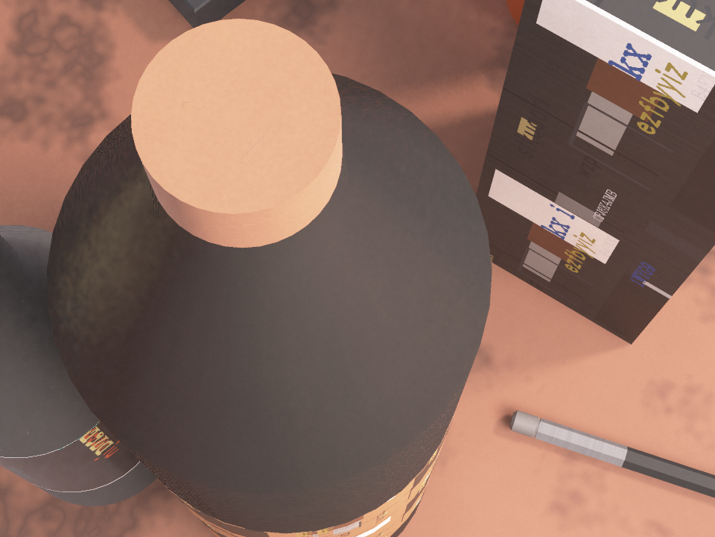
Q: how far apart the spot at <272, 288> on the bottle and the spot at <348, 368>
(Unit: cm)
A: Roughly 2.7 cm in a straight line.
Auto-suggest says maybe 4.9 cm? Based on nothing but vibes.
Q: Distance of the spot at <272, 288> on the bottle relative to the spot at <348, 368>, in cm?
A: That's roughly 2.7 cm.
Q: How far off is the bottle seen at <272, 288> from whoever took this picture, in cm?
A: About 21.9 cm from the camera.
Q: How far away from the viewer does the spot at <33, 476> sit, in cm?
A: I'd say 41.5 cm.
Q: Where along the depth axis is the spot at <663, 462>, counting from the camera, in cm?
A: Somewhere near 48.6 cm.
